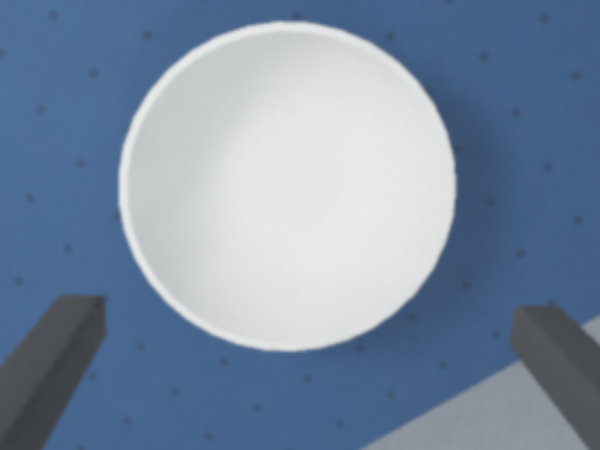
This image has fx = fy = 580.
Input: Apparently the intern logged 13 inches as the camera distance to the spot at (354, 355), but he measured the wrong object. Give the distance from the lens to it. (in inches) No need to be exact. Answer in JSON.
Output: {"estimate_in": 12}
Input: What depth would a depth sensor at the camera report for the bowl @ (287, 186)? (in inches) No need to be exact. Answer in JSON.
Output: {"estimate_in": 11}
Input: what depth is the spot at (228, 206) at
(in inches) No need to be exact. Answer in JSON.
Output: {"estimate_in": 11}
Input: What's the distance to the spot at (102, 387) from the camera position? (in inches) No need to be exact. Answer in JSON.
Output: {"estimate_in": 12}
